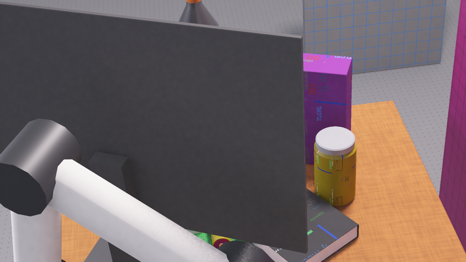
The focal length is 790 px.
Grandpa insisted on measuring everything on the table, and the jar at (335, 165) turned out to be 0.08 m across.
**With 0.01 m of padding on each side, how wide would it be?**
0.1 m.

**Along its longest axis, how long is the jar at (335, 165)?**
Approx. 0.16 m.

